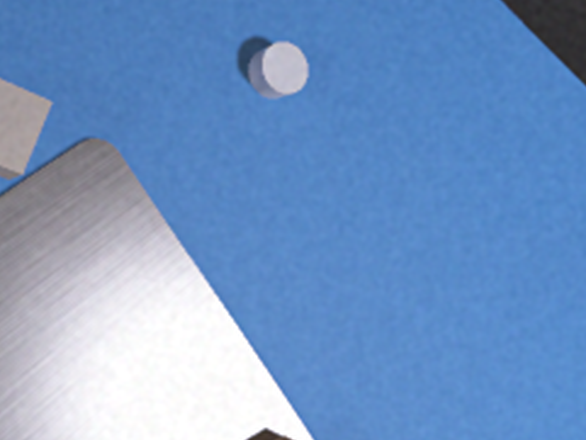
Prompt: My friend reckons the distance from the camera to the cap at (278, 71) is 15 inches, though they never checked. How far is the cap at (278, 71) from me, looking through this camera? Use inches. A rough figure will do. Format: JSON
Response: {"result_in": 13}

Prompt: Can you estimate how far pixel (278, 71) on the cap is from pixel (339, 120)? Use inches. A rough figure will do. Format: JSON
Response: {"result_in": 2}

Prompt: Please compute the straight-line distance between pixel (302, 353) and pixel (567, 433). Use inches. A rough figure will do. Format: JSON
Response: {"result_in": 7}

